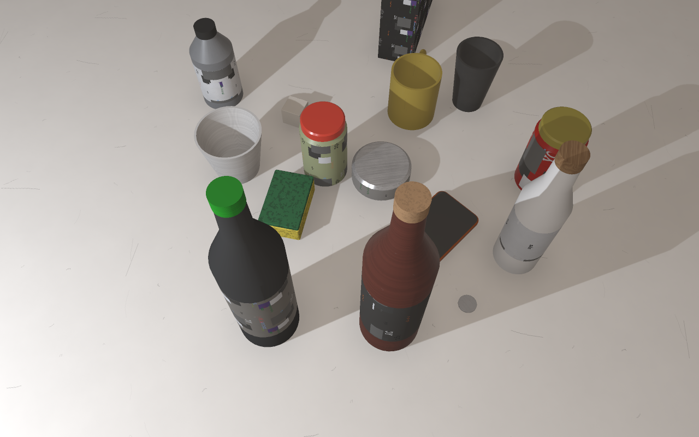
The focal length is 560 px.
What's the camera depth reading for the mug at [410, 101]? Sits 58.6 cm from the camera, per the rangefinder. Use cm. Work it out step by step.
Depth = 58.6 cm (given)
There's nothing to calculate: the depth is 58.6 cm.
